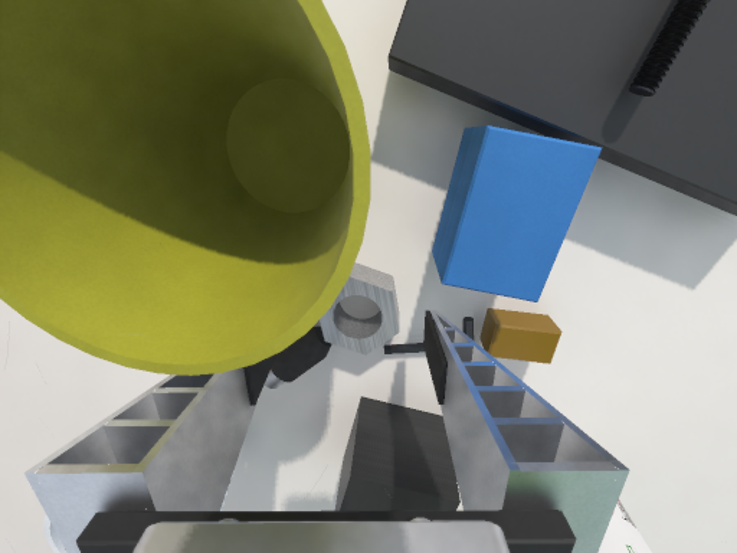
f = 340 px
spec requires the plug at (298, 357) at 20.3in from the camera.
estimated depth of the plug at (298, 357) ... 7.1in
